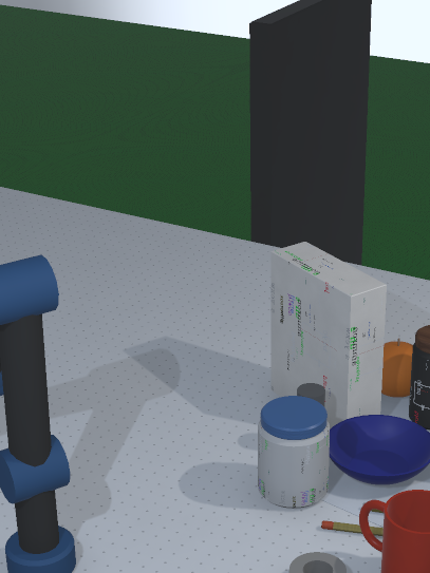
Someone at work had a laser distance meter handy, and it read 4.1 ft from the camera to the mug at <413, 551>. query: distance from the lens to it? 4.1 ft
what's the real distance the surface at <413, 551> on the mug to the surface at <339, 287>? 1.2 ft
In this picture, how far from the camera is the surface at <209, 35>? 21.9 ft
